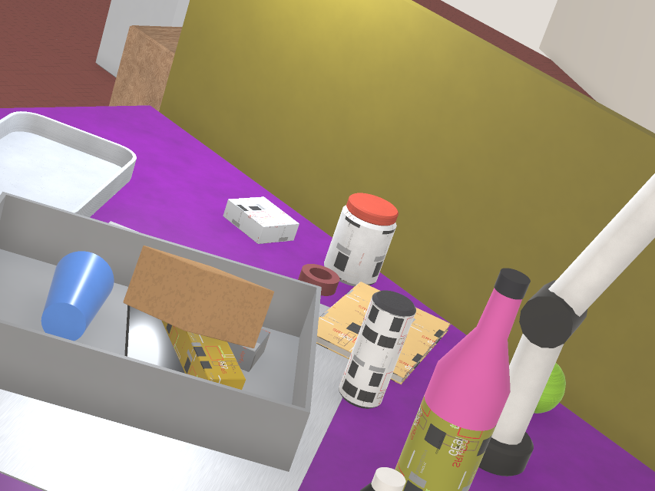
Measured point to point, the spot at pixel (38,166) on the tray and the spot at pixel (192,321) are 0.58 m apart.
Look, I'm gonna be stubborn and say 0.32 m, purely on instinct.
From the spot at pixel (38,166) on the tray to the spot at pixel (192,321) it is 0.58 m.
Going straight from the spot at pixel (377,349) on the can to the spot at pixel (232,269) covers 0.22 m.
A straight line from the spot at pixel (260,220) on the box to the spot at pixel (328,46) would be 0.3 m long.
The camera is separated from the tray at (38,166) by 1.91 m.
